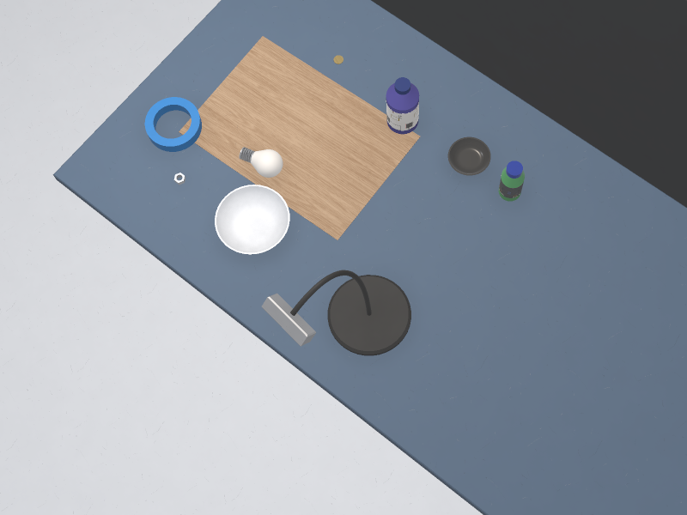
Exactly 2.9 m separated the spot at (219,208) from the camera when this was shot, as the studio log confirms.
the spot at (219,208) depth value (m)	2.9
